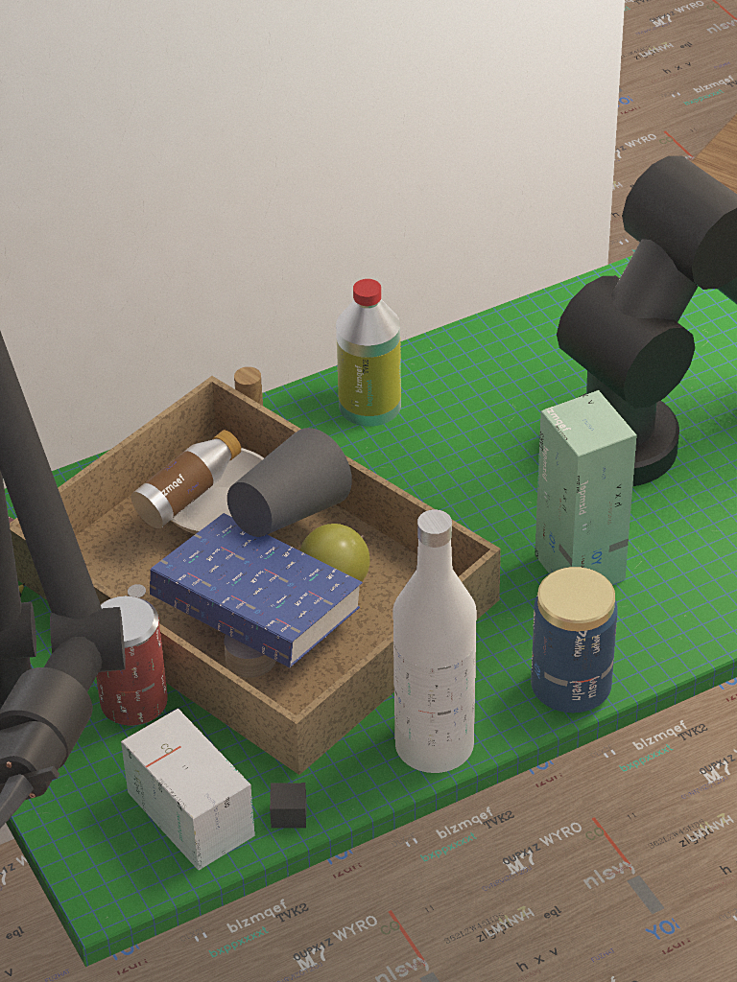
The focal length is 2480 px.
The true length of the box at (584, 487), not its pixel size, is 0.18 metres.
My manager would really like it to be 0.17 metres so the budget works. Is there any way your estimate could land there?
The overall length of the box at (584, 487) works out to 0.18 metres.
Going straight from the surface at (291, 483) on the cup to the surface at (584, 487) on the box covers 0.3 metres.
